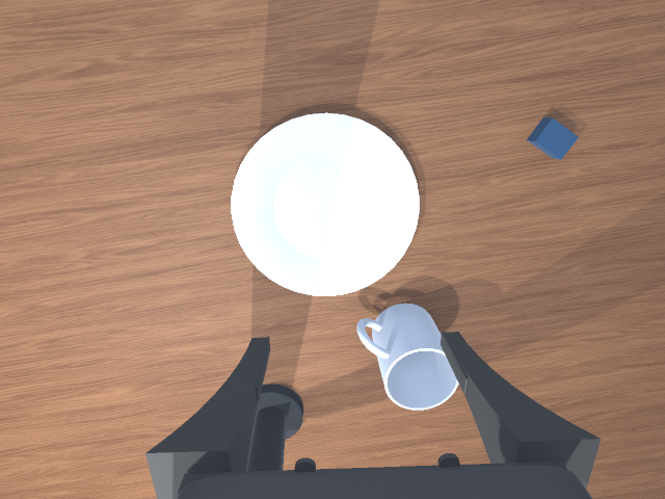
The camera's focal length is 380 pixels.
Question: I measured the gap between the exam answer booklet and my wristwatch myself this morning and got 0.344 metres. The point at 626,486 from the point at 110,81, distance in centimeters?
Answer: Roughly 95.7 cm

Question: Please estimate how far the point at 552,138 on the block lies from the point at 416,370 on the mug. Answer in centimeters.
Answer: Roughly 31.7 cm

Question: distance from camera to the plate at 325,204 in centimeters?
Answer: Roughly 44.7 cm

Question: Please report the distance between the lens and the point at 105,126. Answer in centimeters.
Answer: Roughly 40.9 cm

